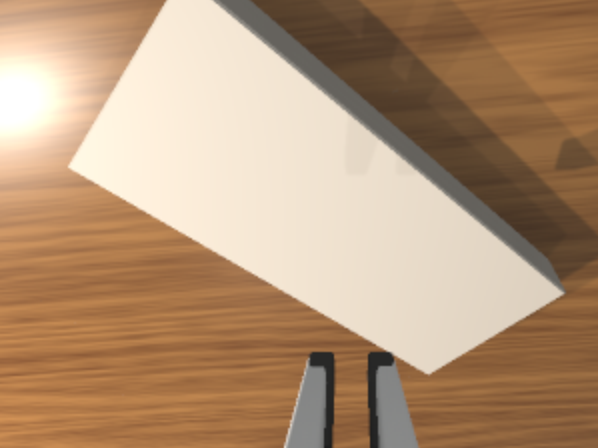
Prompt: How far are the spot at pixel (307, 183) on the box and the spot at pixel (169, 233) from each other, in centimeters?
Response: 8 cm

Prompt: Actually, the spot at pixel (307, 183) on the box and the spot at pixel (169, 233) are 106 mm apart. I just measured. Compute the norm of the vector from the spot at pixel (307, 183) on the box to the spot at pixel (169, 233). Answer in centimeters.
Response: 10.6 cm

